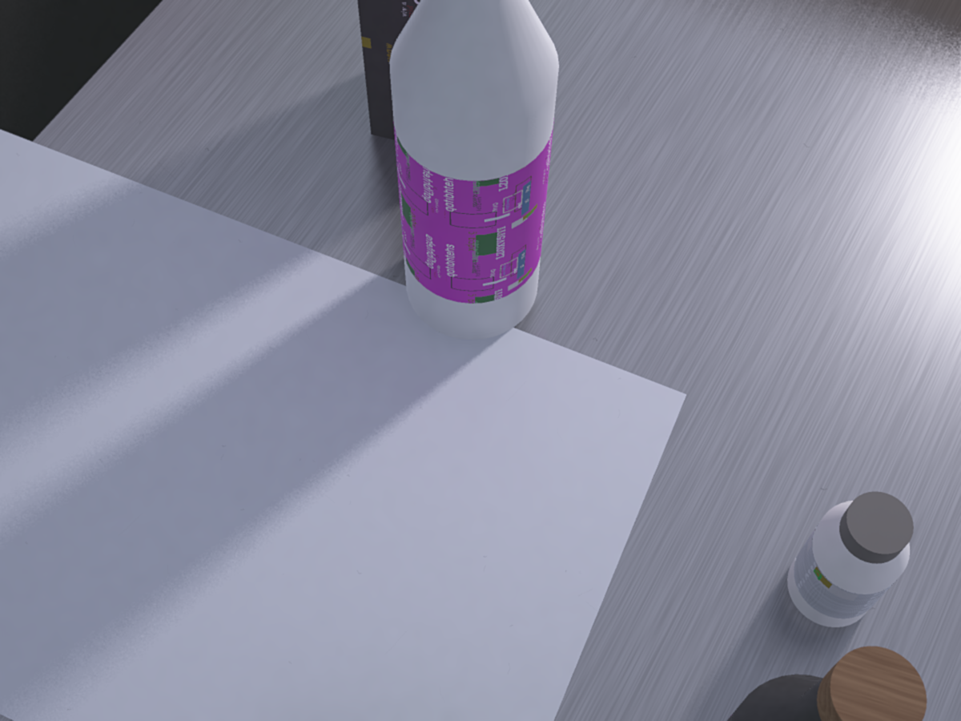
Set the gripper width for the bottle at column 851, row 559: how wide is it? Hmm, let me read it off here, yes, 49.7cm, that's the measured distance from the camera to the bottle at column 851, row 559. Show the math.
Distance from the camera ≈ 49.7 cm (given)
Edge pixels: (816, 526), (887, 589)
Size in pixels = √((887 - 816)² + (589 - 526)²) = 95 px
Focal length ≈ 1280 px
True size = distance from the camera × size in pixels / focal length = 49.7 × 95 / 1280 = 3.7 cm
